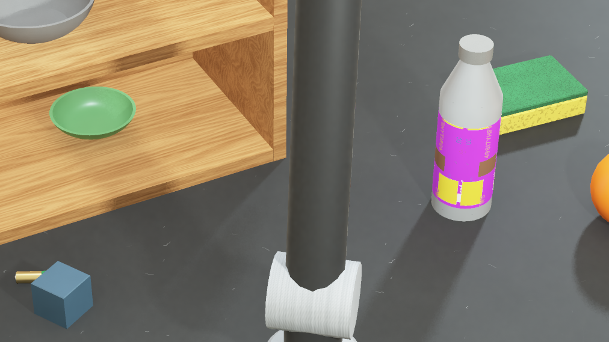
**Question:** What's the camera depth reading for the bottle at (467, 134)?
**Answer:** about 135 cm

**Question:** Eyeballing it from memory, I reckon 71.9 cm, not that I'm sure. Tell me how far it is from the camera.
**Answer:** about 135 cm

